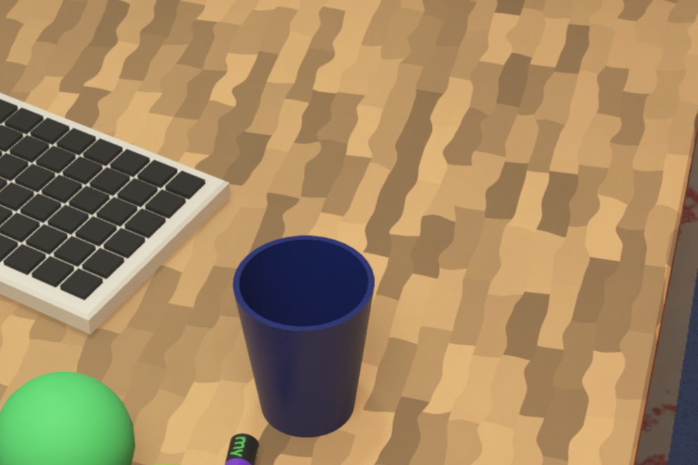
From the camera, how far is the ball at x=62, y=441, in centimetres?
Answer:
87.7 centimeters
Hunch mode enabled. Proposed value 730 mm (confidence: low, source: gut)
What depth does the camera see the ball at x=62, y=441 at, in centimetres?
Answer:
87.7 centimeters
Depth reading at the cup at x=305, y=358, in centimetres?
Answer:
90.5 centimeters
